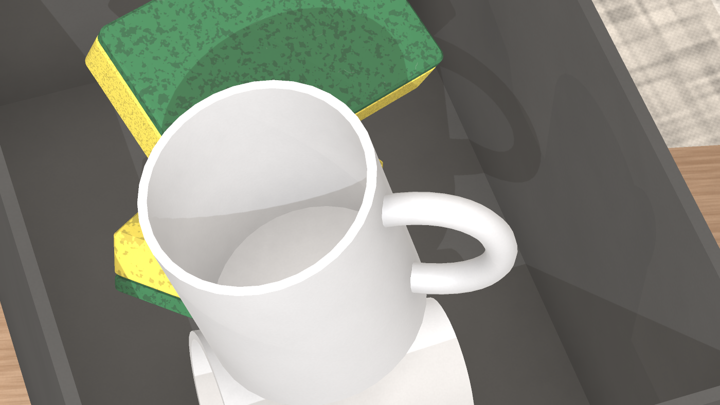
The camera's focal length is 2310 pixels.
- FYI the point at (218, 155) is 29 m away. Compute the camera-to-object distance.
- 29 m can't be right. It looks like about 29 inches.
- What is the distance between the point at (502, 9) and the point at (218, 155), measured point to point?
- 5.8 inches
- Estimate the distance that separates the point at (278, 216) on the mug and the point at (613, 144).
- 4.5 inches
